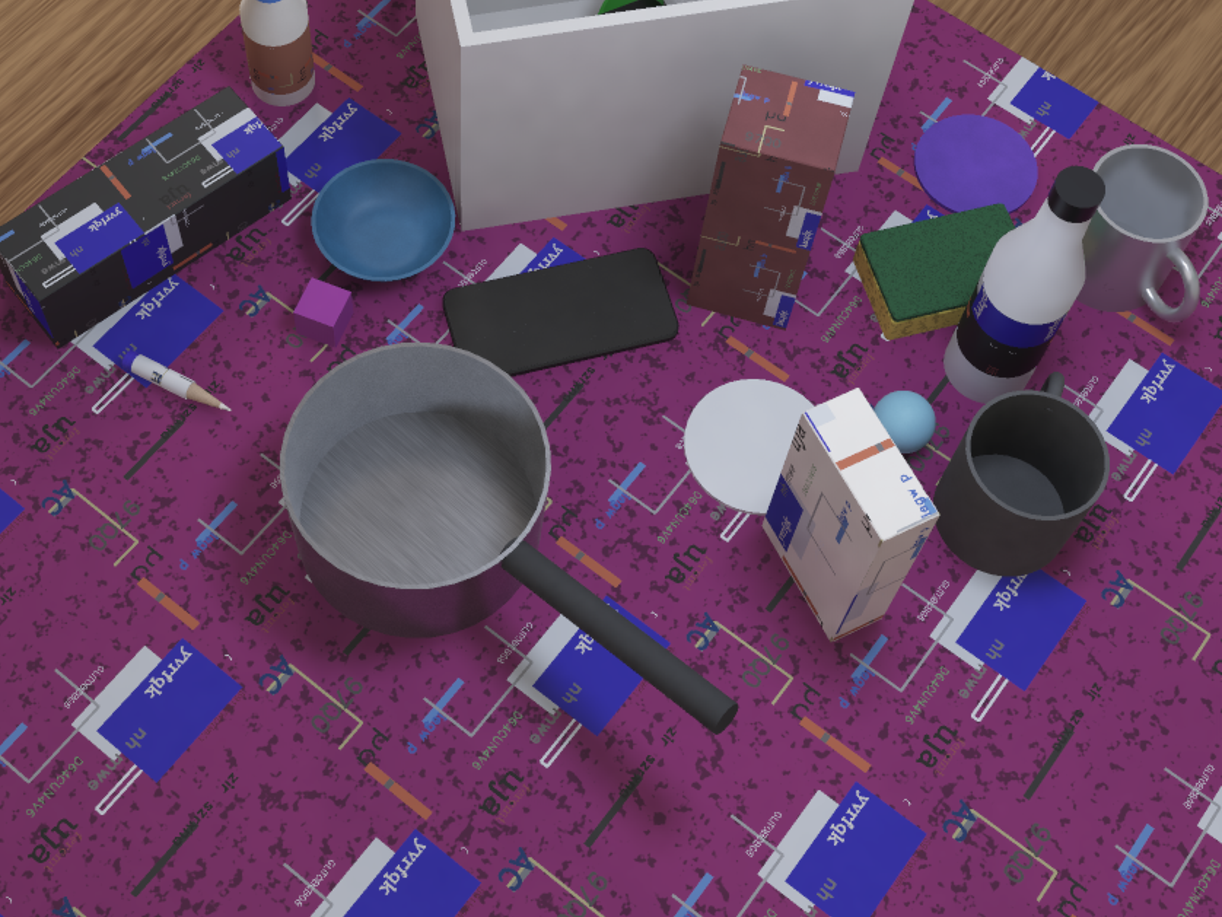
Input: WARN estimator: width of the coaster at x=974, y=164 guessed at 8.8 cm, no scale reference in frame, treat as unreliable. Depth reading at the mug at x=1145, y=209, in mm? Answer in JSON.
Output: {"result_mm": 1359}
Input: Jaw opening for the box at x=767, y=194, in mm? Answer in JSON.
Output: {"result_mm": 71}
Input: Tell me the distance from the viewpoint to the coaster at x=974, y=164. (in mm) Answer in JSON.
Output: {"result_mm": 1407}
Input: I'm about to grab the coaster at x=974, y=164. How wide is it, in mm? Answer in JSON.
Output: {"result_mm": 90}
